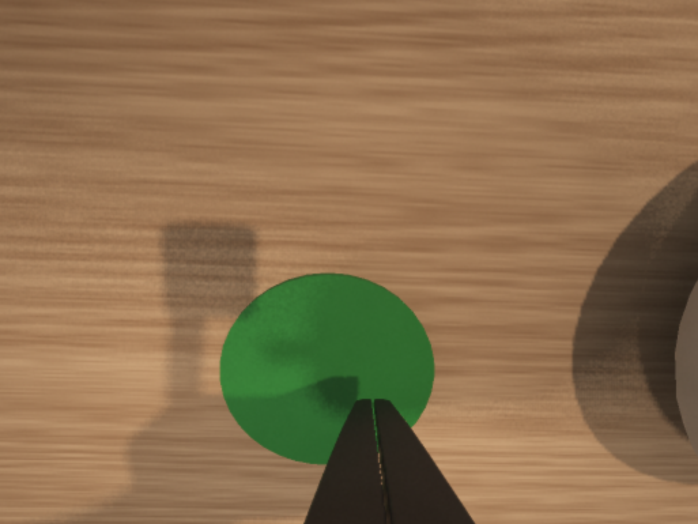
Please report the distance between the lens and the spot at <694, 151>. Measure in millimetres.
About 153 millimetres.

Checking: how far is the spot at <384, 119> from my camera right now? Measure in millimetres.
Estimated at 144 millimetres.

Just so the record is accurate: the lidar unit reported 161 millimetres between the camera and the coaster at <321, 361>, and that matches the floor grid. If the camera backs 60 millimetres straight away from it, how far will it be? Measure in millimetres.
It works out to 221 millimetres.

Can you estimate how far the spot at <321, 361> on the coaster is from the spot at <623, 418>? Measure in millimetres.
It comes to 163 millimetres.

